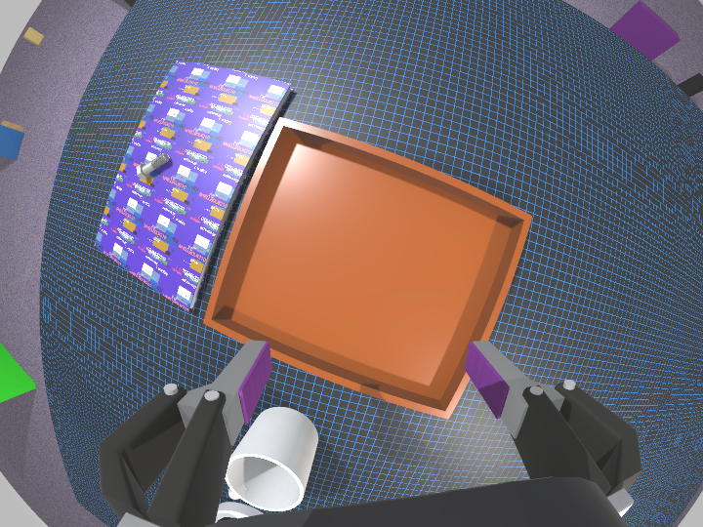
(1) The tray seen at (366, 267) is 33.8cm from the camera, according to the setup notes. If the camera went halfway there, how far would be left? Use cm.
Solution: 16.9cm.
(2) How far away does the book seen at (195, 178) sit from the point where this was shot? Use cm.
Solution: 33.5cm.
